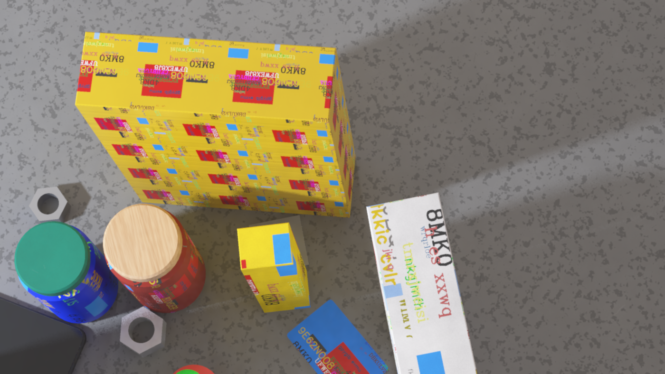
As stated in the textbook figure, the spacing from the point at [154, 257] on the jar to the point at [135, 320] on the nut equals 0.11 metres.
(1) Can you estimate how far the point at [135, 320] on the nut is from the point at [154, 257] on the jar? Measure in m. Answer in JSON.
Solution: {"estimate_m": 0.11}
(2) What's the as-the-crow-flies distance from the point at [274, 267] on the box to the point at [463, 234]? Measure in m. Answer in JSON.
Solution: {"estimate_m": 0.2}
